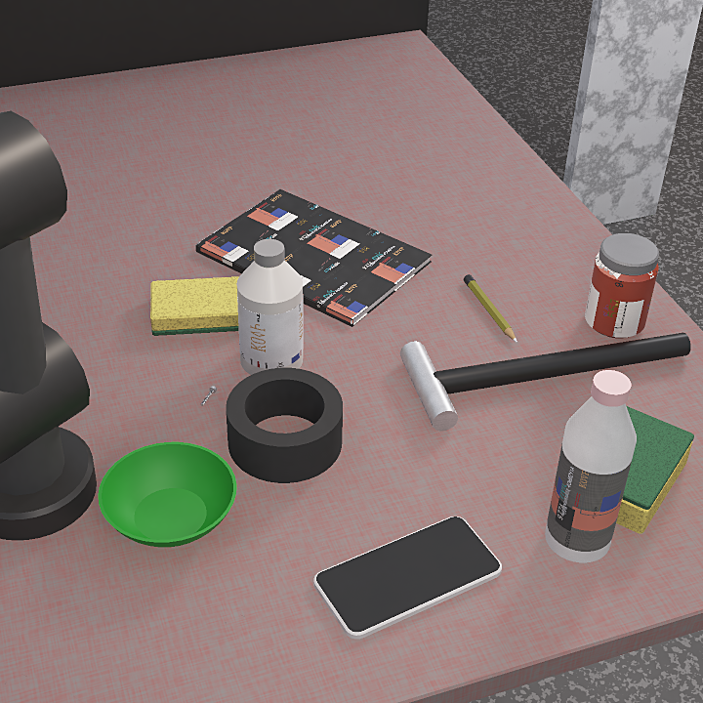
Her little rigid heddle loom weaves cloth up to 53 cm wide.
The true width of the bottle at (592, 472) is 5.6 cm.
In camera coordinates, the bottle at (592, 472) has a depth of 97.1 cm.
